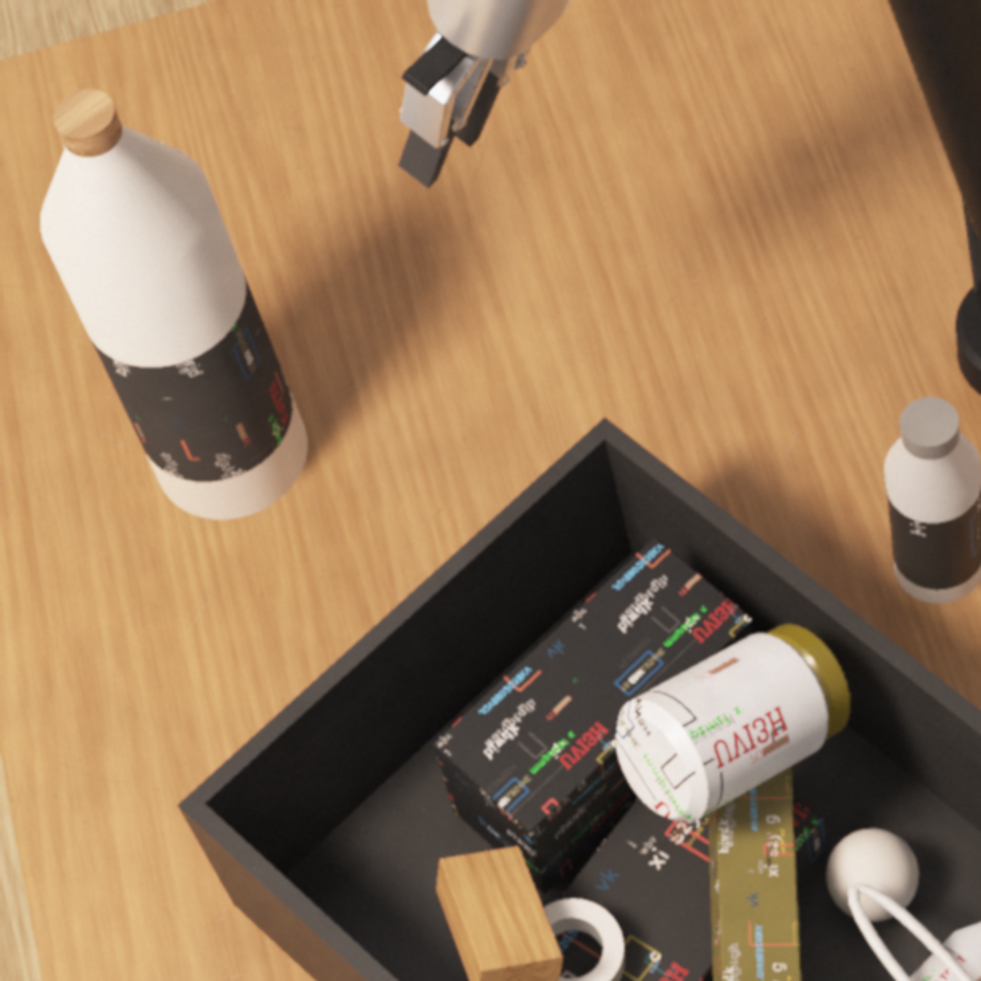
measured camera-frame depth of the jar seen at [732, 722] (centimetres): 151
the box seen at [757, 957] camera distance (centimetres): 153
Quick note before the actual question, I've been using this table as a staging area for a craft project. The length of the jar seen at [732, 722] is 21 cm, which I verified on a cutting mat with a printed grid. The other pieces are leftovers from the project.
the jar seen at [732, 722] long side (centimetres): 21
